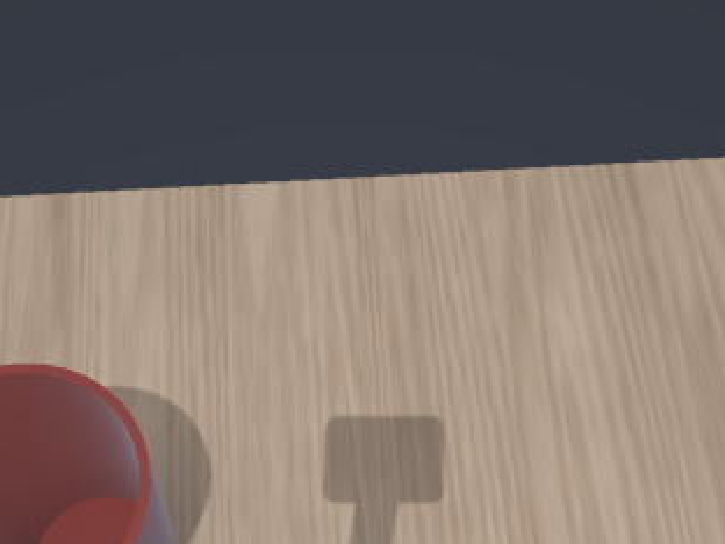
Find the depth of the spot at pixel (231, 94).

around 1327 millimeters

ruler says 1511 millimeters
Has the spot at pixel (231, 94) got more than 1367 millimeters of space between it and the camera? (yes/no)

yes

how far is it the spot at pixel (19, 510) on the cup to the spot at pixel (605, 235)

around 306 millimeters

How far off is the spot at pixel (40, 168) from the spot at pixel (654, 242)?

around 1186 millimeters

